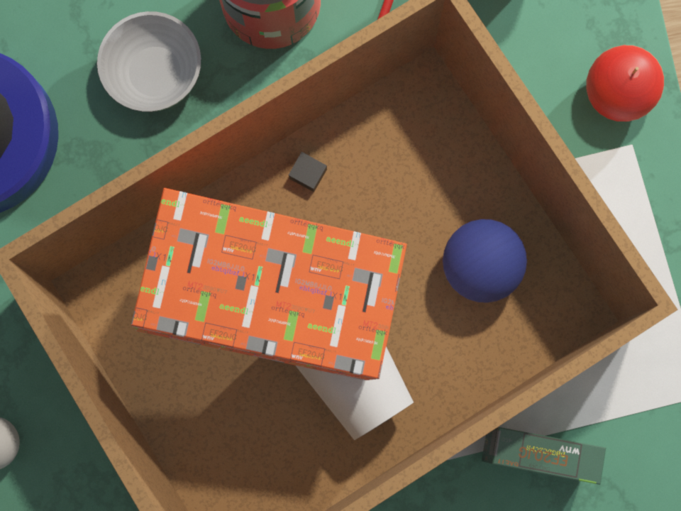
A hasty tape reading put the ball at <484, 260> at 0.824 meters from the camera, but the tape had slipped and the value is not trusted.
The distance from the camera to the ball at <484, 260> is 0.85 meters.
